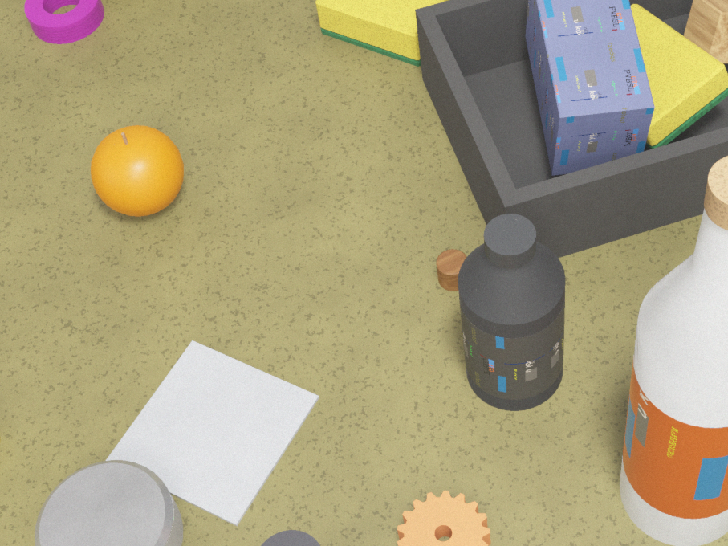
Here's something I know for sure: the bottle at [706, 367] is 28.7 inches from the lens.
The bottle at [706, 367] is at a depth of 28.7 inches.
